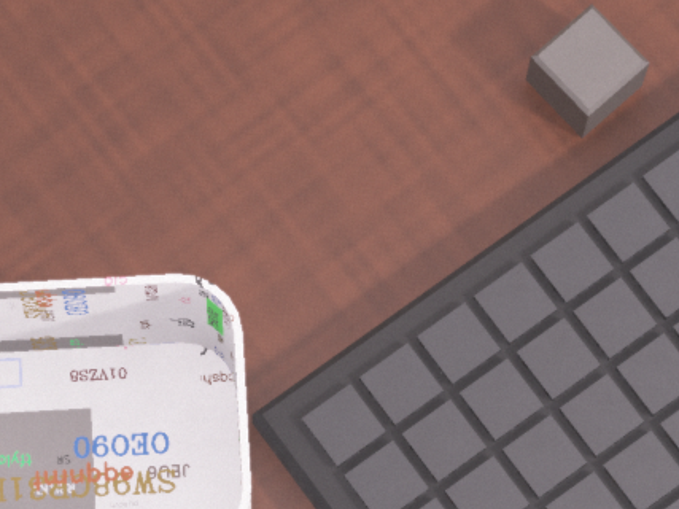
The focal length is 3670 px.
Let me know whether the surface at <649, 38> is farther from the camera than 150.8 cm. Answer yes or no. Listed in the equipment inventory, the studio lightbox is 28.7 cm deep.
No
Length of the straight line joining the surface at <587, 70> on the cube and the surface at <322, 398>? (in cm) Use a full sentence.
The Euclidean distance from the surface at <587, 70> on the cube to the surface at <322, 398> measures 11.5 cm.
